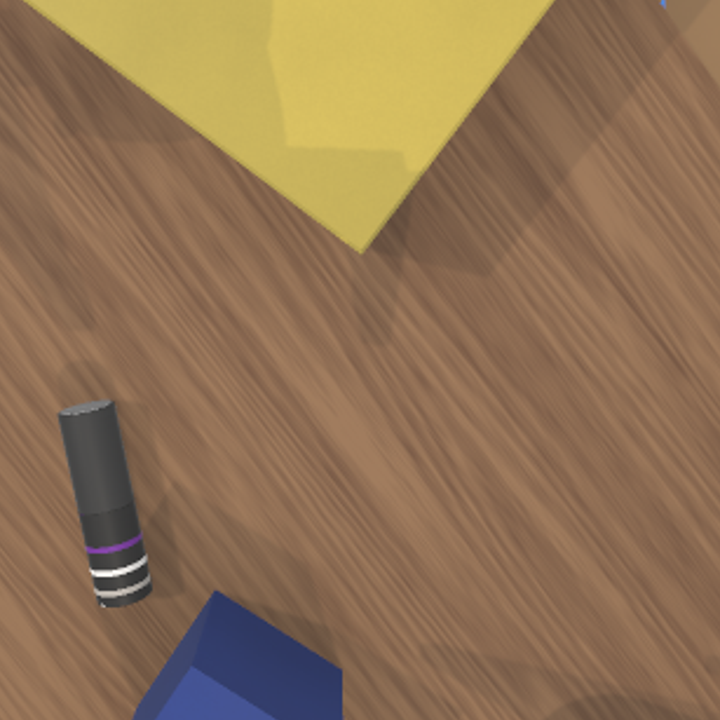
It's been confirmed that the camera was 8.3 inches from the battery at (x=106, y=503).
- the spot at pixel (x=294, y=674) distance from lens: 8.5 inches.
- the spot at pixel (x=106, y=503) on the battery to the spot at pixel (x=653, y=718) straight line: 6 inches.
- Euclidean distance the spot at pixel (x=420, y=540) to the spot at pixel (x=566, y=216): 3.5 inches.
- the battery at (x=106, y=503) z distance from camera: 8.3 inches.
